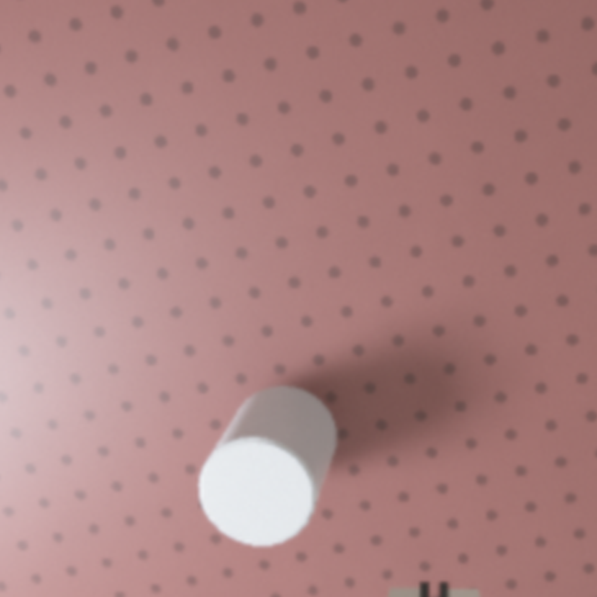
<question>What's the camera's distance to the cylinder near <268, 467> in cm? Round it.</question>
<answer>About 38 cm.</answer>
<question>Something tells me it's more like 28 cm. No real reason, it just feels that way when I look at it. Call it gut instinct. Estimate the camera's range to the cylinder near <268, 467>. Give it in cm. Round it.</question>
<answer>Roughly 38 cm.</answer>
